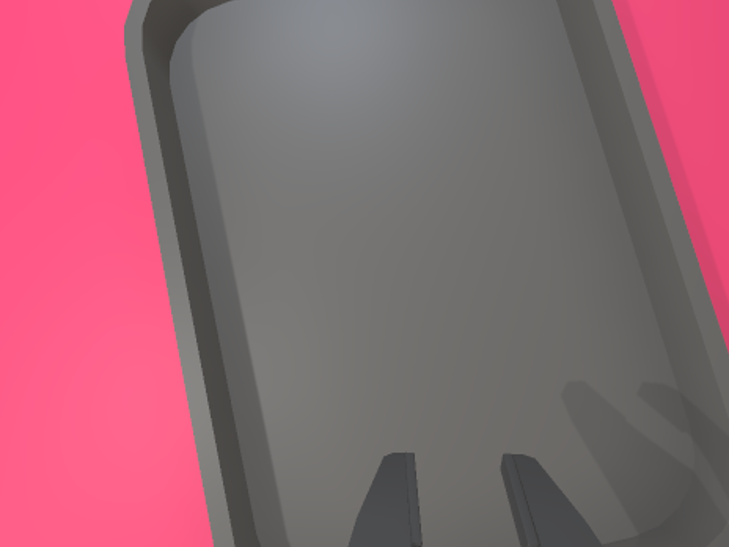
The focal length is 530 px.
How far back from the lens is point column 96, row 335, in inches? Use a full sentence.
The camera sees point column 96, row 335 at a depth of 9.8 in.

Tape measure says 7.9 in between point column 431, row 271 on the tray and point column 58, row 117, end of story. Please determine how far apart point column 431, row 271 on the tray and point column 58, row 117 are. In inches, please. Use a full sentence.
Measured in 3D, the distance from point column 431, row 271 on the tray to point column 58, row 117 is 7.9 in.

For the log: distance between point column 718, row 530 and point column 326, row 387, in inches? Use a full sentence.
A straight line from point column 718, row 530 to point column 326, row 387 would be 6.5 in long.

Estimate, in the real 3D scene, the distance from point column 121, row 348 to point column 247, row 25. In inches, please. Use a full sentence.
From point column 121, row 348 to point column 247, row 25 it is 6.7 in.

